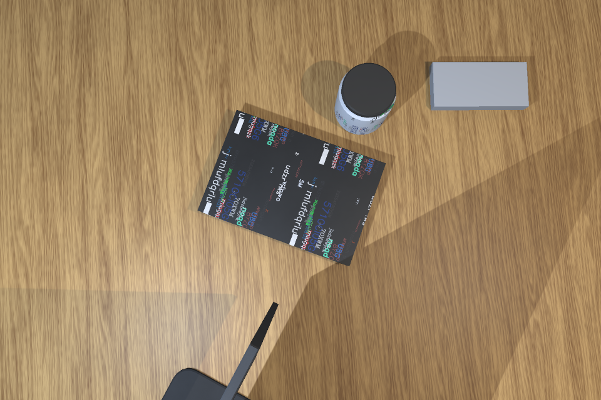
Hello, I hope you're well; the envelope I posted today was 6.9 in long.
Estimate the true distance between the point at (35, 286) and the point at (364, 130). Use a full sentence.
As the crow flies, the point at (35, 286) to the point at (364, 130) is 22.4 in.
